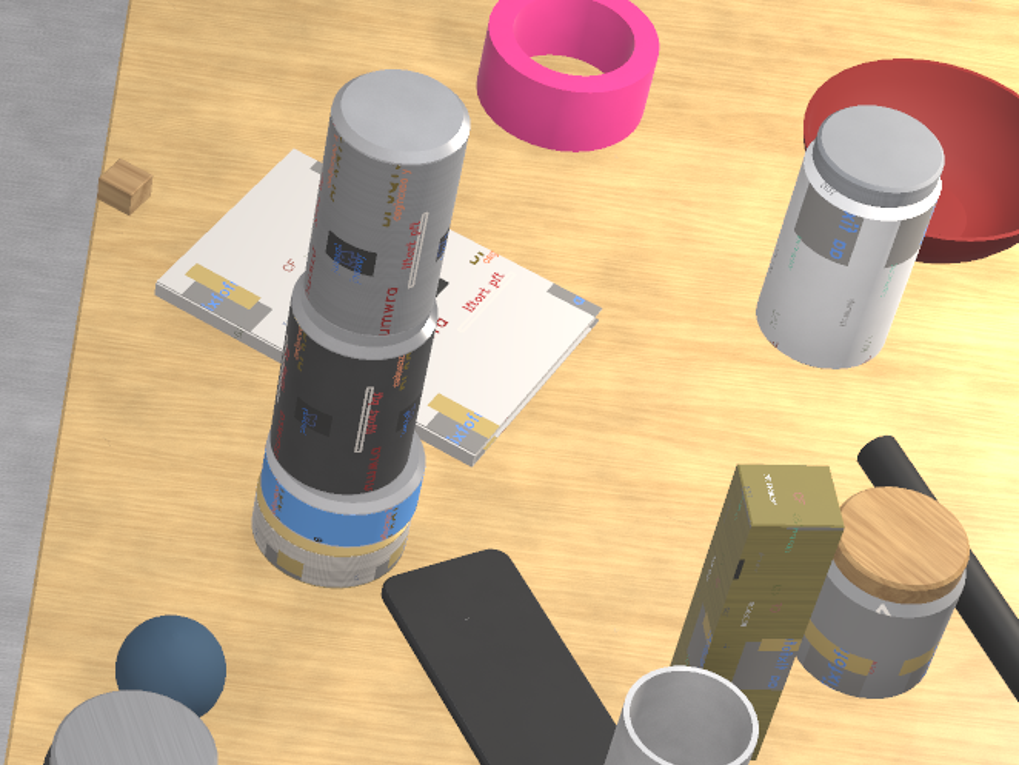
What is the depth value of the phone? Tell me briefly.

It's 1.6m away.

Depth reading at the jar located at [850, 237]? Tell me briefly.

That's 1.69m.

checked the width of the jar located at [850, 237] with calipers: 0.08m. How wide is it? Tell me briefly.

0.08m

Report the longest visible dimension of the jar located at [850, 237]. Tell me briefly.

0.16m end to end.

